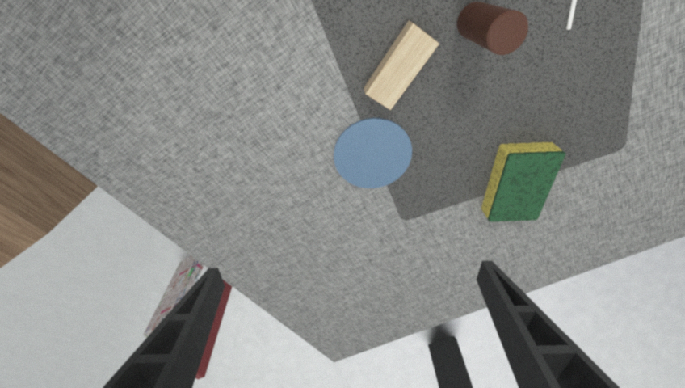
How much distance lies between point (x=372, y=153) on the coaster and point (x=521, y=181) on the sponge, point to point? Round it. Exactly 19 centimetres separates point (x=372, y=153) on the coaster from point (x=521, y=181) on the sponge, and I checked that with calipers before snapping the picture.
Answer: I get 19 centimetres.
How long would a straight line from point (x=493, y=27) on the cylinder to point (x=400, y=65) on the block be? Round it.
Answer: I get 9 centimetres.
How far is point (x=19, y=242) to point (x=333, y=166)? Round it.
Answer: Straight line: 113 centimetres.
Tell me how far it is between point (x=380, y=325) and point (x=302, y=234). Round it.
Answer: I get 28 centimetres.
